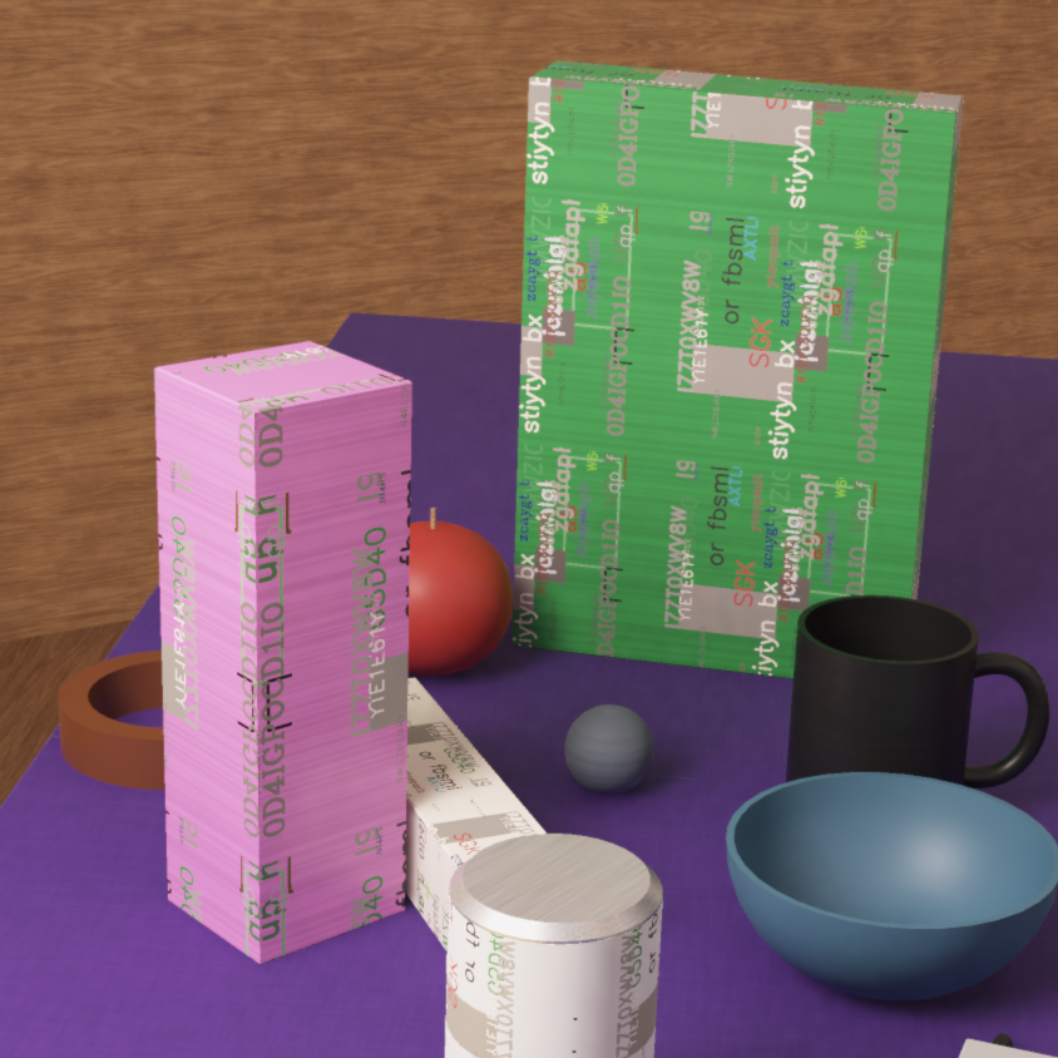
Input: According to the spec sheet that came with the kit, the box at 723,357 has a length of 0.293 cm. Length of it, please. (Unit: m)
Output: That 0.293 cm doesn't fit this picture. I'd estimate 0.293 m.
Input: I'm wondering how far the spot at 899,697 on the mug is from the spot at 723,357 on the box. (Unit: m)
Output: 0.232 m.
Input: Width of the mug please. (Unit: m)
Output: 0.114 m.
